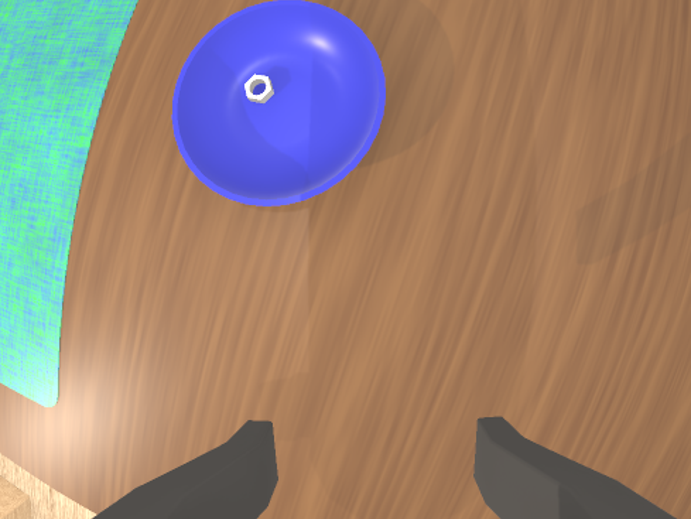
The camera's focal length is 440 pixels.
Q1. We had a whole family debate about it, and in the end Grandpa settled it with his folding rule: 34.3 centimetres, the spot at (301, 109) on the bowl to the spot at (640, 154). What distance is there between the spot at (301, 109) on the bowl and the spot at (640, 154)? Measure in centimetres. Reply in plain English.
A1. From what you told me, 34.3 centimetres.

